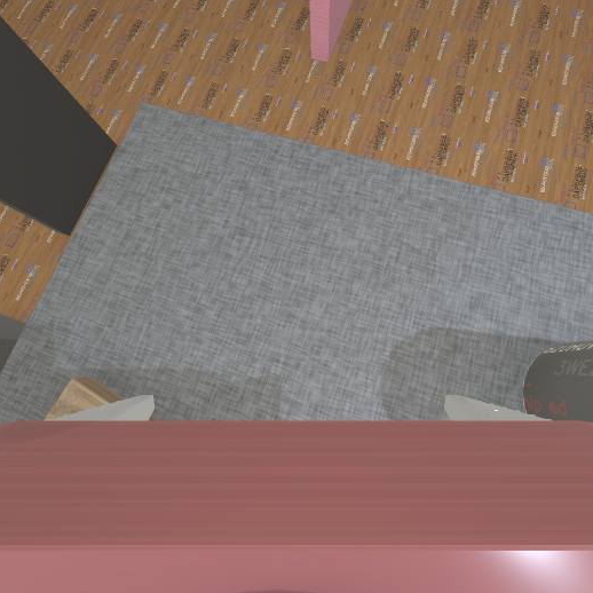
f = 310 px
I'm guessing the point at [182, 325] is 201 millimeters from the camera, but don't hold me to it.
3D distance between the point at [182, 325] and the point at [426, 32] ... 1881 millimeters
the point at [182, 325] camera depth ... 221 millimeters
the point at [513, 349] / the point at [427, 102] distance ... 1519 millimeters
